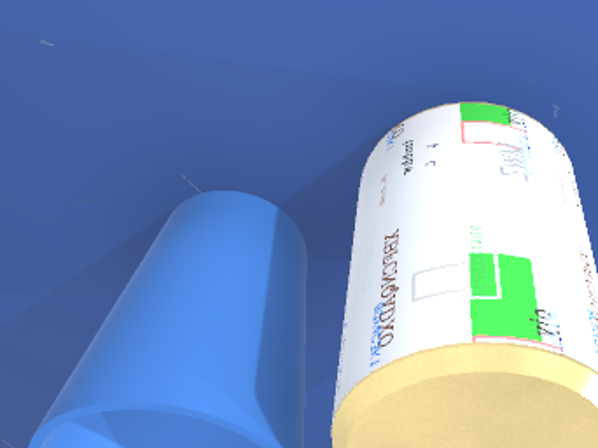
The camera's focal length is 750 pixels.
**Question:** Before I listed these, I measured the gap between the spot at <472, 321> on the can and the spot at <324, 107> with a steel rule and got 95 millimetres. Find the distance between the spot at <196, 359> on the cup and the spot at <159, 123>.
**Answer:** 81 millimetres

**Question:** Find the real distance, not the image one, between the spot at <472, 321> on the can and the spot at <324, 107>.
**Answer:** 95 millimetres

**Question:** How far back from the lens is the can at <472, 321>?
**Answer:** 142 millimetres

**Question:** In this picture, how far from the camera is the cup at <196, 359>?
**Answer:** 178 millimetres

